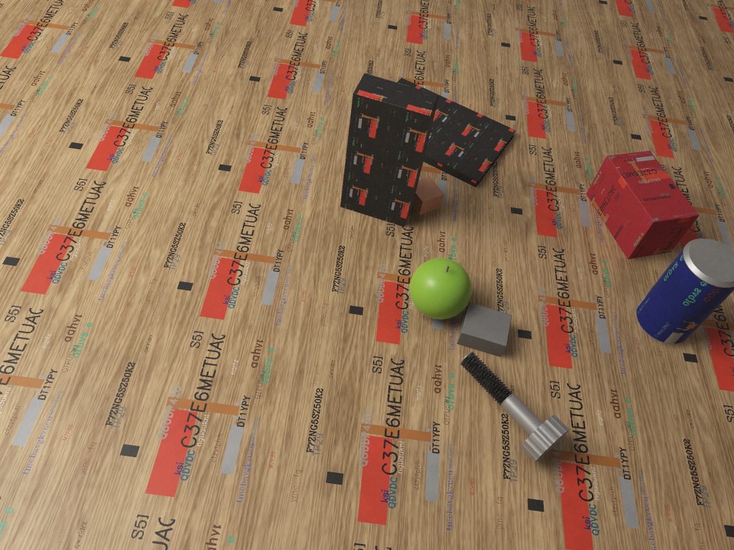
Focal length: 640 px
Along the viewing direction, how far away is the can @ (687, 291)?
Maybe 686 millimetres.

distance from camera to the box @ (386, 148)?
About 733 millimetres from the camera.

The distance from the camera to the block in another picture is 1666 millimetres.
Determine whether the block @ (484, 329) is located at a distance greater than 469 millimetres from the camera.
Yes.

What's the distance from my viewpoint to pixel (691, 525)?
That's 628 millimetres.

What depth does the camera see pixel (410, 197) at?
Its depth is about 779 millimetres.

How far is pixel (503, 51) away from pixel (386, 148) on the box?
Looks like 476 millimetres.

